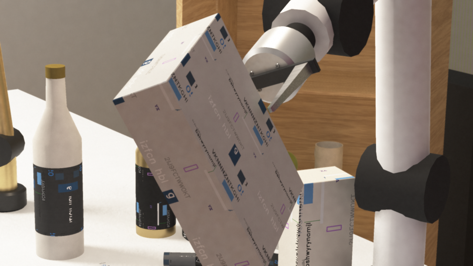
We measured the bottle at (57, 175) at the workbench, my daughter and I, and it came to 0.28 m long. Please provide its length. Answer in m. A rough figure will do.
0.28 m
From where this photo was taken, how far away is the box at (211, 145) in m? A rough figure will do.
0.96 m
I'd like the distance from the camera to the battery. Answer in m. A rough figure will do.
1.59 m
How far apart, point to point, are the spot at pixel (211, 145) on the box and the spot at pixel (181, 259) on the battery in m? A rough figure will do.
0.65 m
